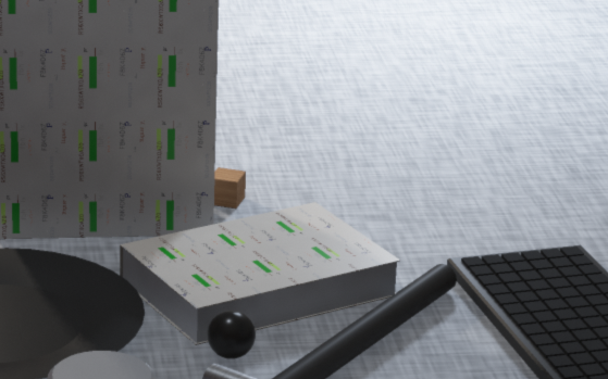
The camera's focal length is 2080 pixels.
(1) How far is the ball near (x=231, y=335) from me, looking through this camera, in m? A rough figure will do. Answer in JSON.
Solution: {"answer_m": 1.7}
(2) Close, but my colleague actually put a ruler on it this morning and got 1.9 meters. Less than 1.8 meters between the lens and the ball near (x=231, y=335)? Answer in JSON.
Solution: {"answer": false}
